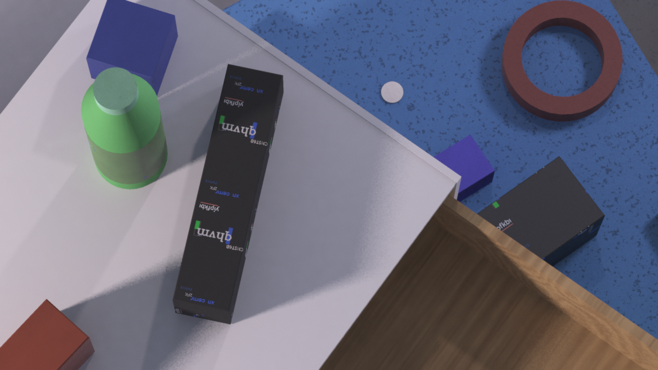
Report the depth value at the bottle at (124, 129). Approximately 1.88 metres.
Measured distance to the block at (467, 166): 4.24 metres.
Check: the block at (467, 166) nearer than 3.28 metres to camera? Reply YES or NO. NO.
